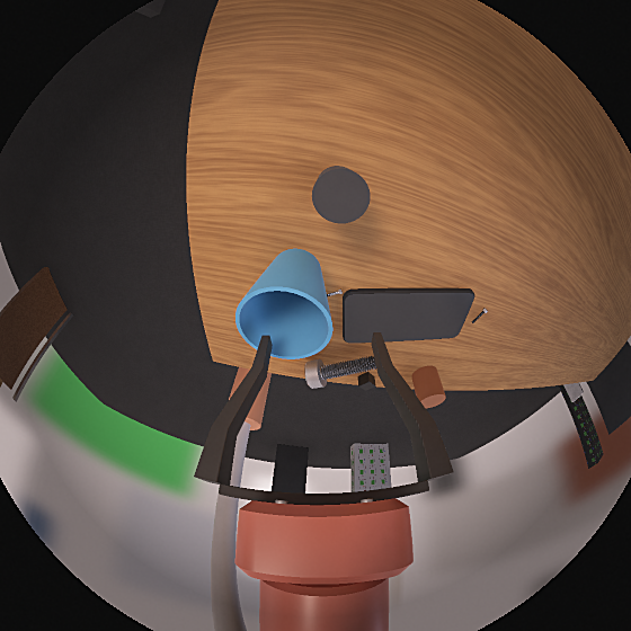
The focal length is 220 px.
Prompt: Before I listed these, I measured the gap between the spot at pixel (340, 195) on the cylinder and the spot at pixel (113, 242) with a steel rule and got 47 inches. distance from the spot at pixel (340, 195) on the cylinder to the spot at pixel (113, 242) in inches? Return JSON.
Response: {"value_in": 47}

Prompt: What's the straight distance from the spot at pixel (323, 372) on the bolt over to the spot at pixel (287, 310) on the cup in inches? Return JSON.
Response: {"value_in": 4}

